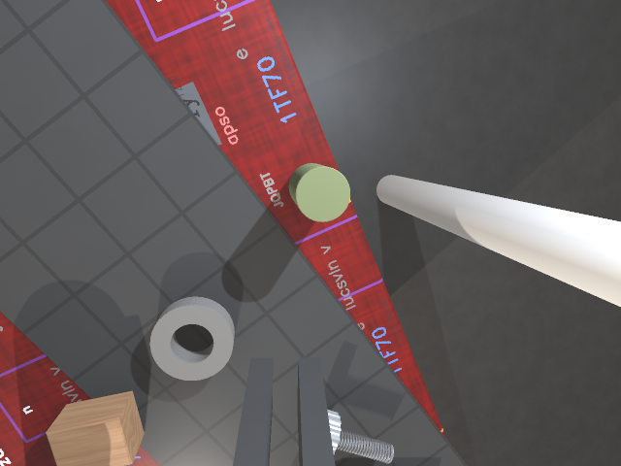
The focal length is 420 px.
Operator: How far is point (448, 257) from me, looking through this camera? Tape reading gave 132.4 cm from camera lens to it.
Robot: 132.4 cm.
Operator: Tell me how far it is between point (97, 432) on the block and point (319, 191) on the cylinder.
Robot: 23 cm.
